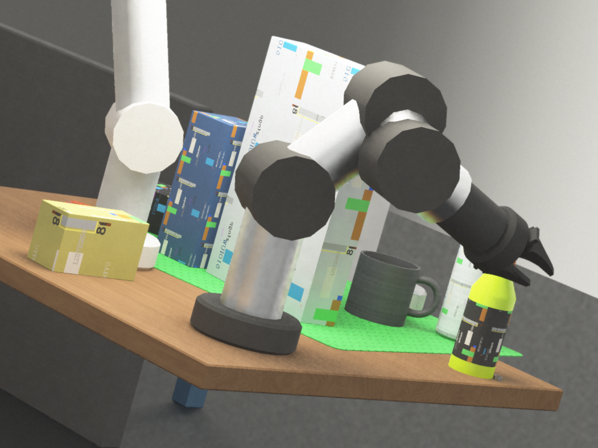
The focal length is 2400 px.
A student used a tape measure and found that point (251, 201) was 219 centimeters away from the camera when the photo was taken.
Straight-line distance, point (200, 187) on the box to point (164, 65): 17 centimeters.
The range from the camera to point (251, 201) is 219 centimeters.
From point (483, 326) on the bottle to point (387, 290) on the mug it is 17 centimeters.
